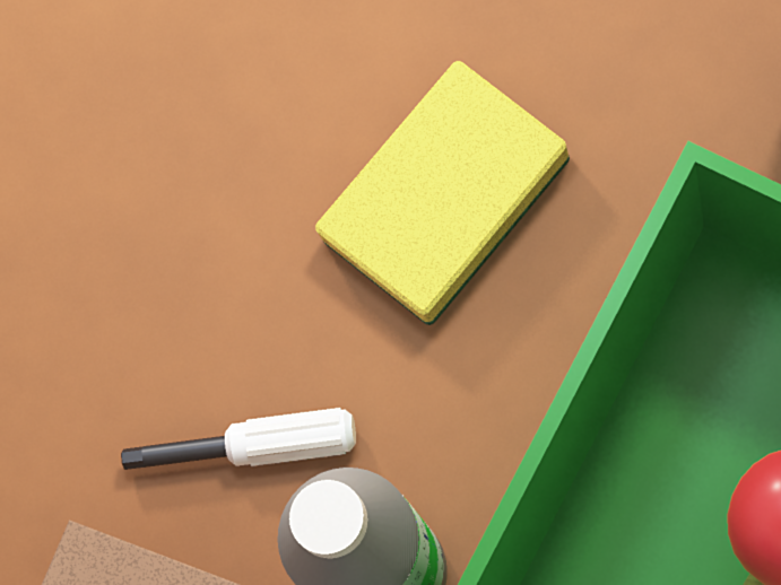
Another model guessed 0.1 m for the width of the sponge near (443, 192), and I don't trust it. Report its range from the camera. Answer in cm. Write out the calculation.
True size ≈ 7.2 cm
Endpoints: (386, 143), (502, 240)
Size in the image = √((502 - 386)² + (240 - 143)²) = 151 px
Focal length ≈ 2950 px
Depth = focal length · true size / size in the image = 2950 · 7.2 / 151 = 140.7 cm
